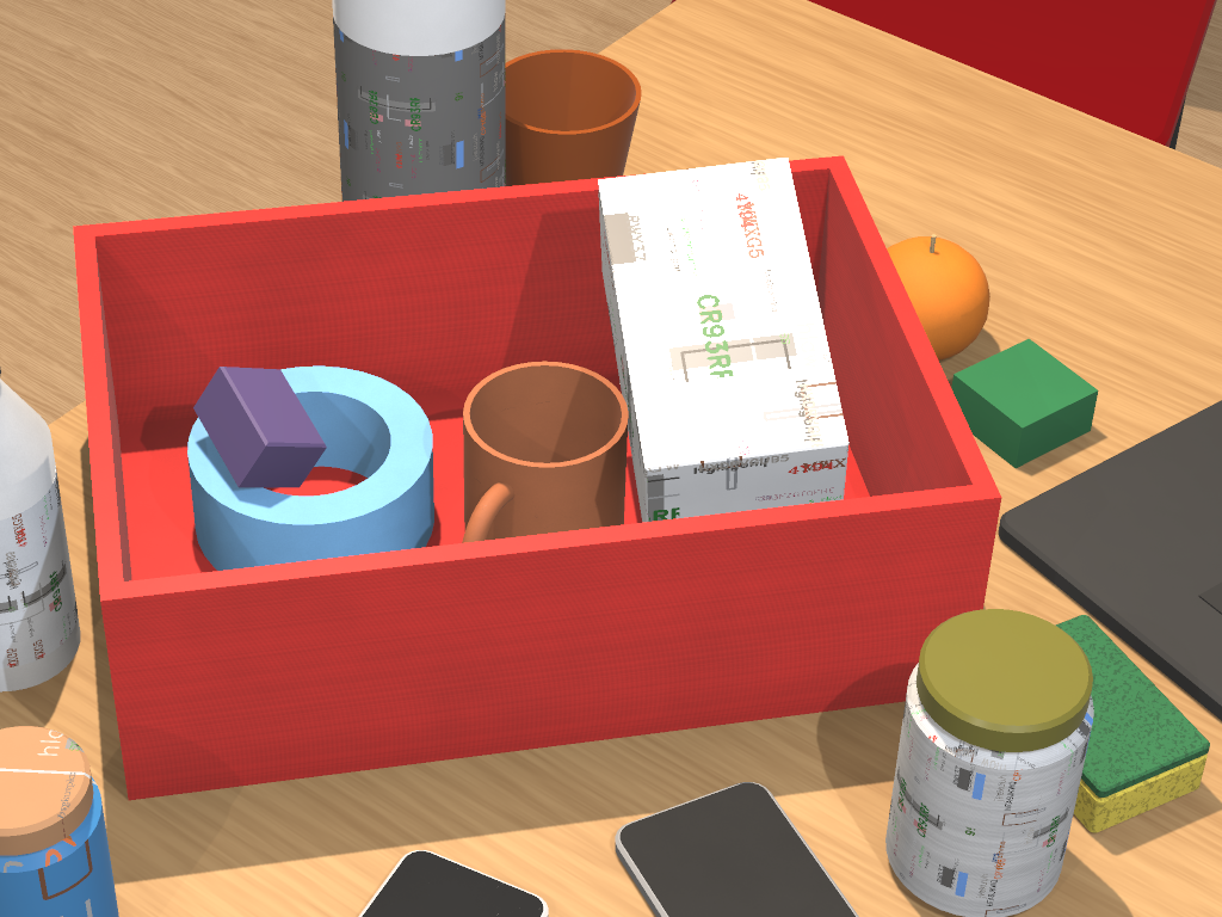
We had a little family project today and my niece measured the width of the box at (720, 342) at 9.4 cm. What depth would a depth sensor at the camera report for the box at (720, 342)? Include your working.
Real size = 9.4 cm (from the question)
Edges: (615, 356), (823, 323)
Size in the image = √((823 - 615)² + (356 - 323)²) = 211 px
Focal length ≈ 2620 px
Distance = focal length × real size / size in the image = 2620 × 9.4 / 211 = 116.7 cm
